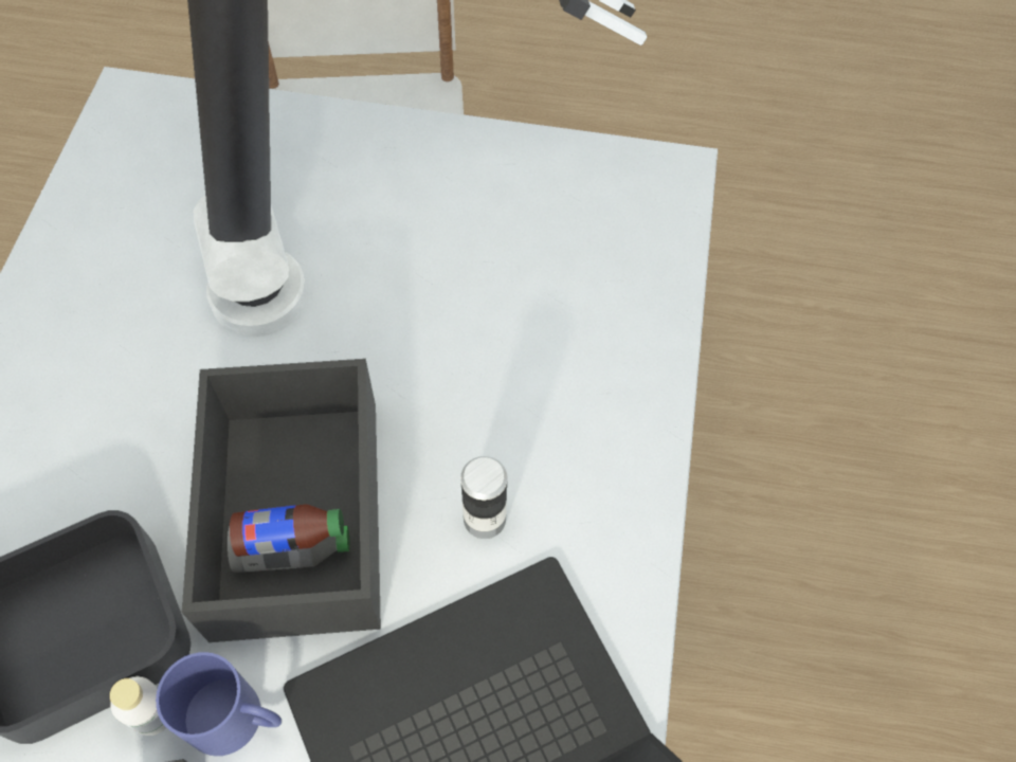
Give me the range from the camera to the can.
1145 mm
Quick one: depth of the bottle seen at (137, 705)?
1070 mm
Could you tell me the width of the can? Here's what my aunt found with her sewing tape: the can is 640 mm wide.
Roughly 50 mm. The 640 mm figure must have the wrong number or unit.
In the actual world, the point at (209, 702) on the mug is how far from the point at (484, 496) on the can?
389 mm
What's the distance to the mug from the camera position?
1155 mm
